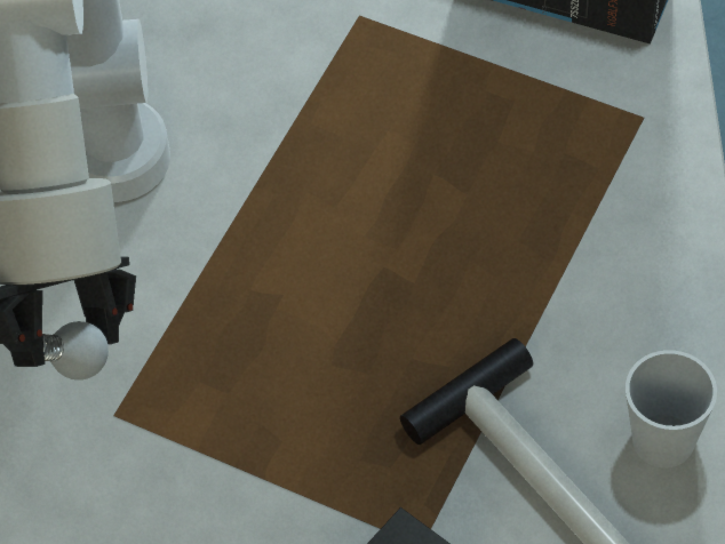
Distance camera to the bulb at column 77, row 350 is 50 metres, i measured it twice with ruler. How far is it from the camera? Roughly 1.45 metres. The 50 metres figure must have the wrong number or unit.
